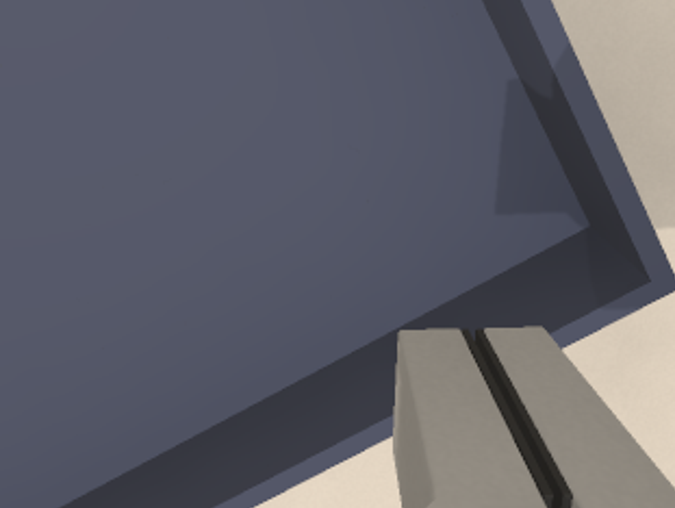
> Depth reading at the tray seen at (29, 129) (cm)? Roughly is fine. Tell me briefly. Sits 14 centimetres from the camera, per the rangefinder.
It's 14 centimetres.
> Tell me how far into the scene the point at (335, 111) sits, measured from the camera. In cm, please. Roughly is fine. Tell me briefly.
The depth is 15 centimetres.
